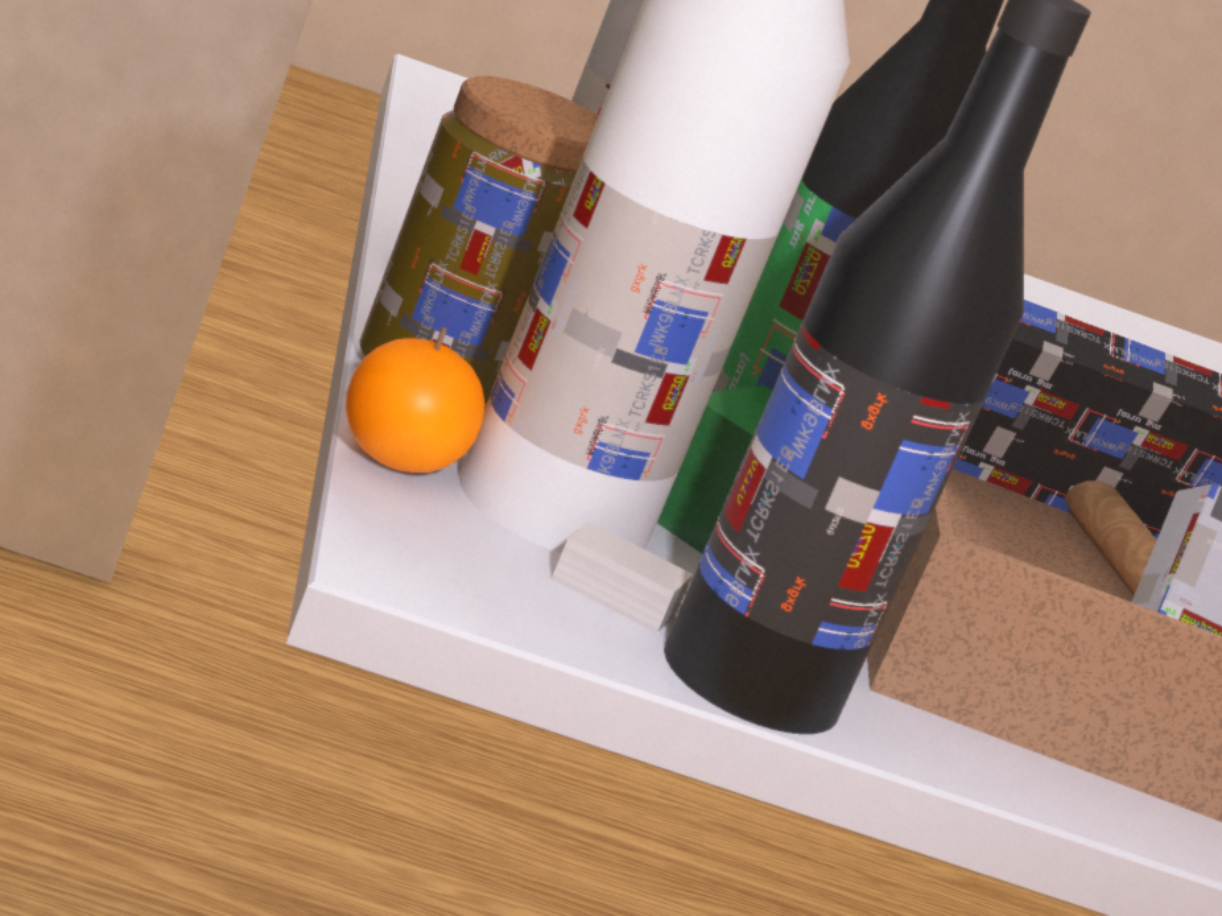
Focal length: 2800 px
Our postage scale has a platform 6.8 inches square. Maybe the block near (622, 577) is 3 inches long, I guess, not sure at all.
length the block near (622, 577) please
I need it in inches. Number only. 2
